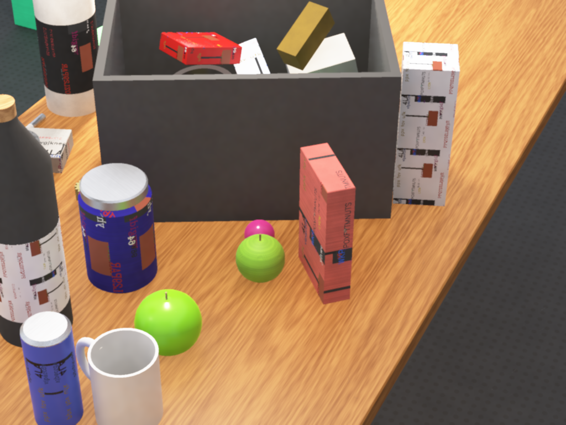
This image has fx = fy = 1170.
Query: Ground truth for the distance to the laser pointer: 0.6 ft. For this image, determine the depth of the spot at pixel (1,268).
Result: 4.3 ft
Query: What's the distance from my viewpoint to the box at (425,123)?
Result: 5 ft
